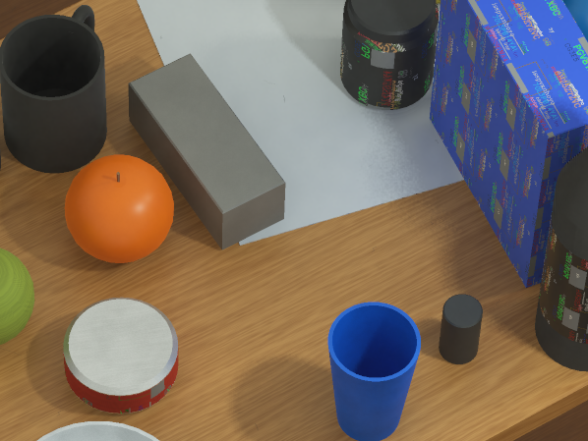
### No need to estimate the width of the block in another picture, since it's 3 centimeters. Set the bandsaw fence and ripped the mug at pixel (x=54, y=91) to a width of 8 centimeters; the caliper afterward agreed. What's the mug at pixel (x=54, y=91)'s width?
8 centimeters

